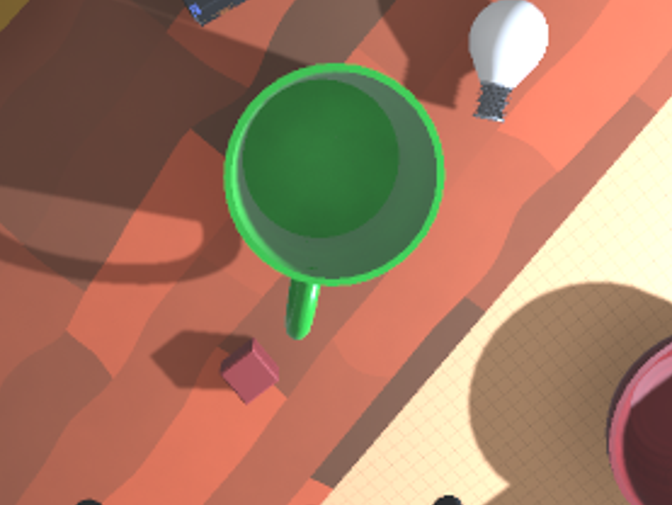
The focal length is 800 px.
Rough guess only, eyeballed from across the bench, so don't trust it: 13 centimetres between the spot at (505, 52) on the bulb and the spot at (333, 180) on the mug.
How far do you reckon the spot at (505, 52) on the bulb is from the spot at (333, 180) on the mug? approx. 10.4 centimetres
